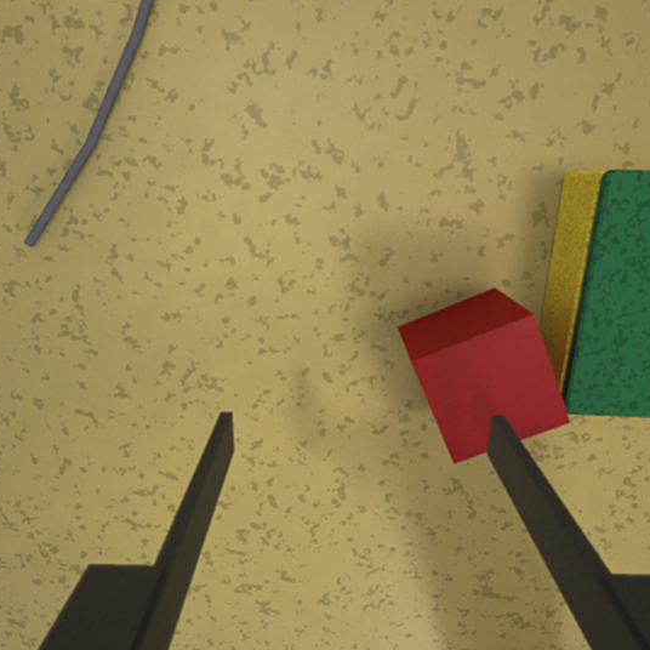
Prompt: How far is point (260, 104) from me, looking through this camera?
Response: Roughly 8.2 in

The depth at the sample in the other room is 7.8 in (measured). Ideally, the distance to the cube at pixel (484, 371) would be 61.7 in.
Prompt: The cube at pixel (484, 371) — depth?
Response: Roughly 7.4 in

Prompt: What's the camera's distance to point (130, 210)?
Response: Roughly 8.7 in

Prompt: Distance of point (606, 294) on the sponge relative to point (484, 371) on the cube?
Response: Roughly 2.2 in

